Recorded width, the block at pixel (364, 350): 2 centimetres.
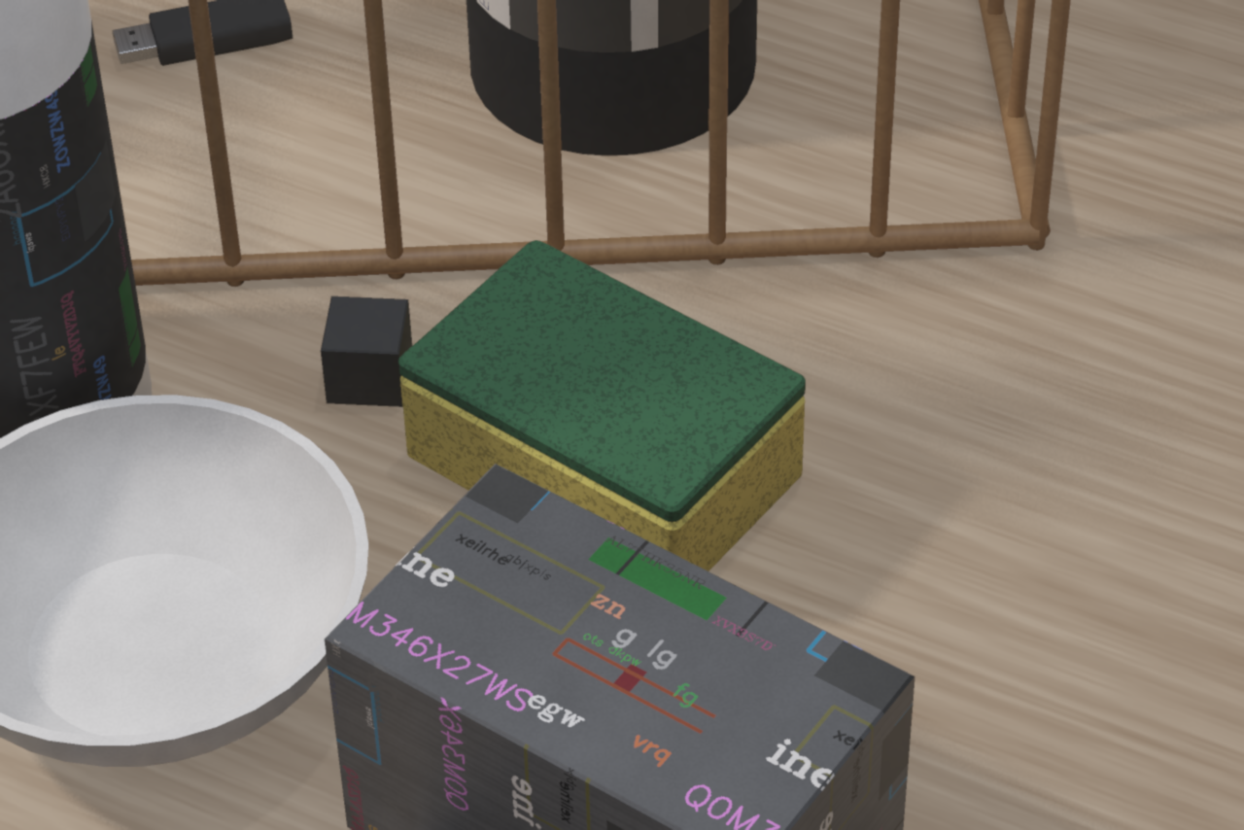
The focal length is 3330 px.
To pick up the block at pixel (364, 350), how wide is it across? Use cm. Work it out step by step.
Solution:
True size ~ 2.0 cm, as given
Answer: 2.0 cm
